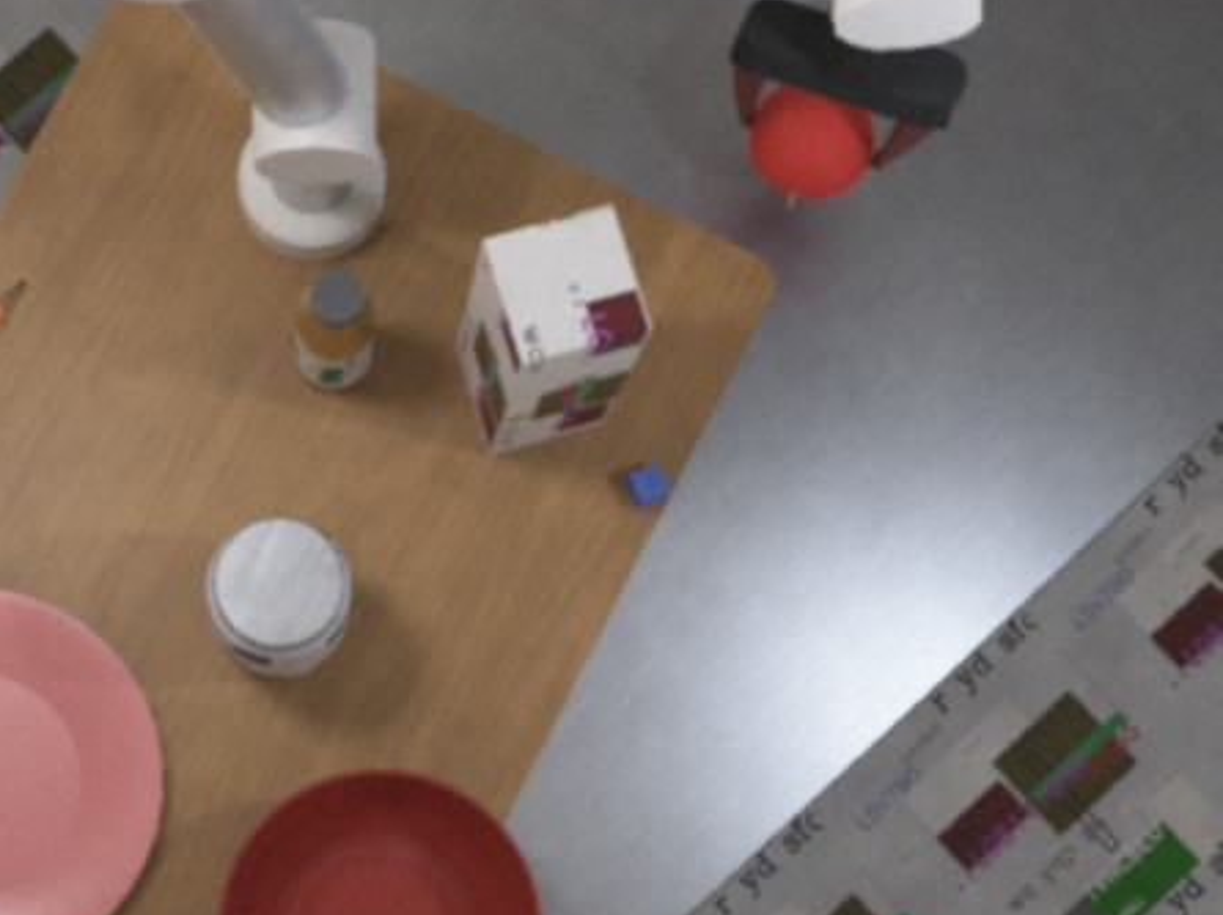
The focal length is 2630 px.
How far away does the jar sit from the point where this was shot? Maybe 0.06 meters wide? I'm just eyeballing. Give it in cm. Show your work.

Real span ≈ 7.7 cm
Opposite edges: (213, 610), (350, 582)
Span in pixels = √((350 - 213)² + (610 - 582)²) = 140 px
Distance = focal length × real span / span in pixels = 2630 × 7.7 / 140 = 144.7 cm
